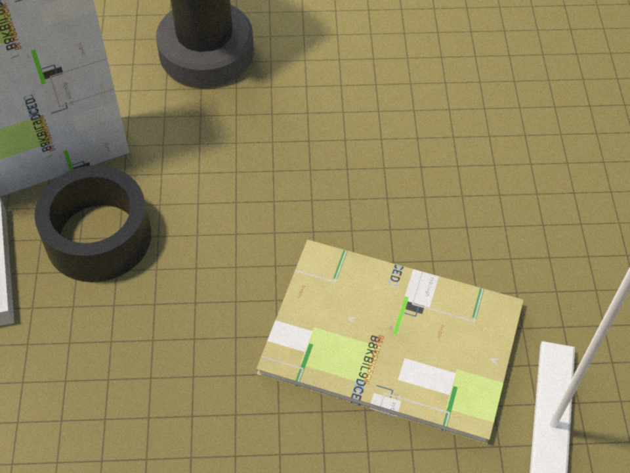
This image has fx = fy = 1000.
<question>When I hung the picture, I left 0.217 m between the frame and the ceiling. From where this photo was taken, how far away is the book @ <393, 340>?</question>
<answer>0.915 m</answer>
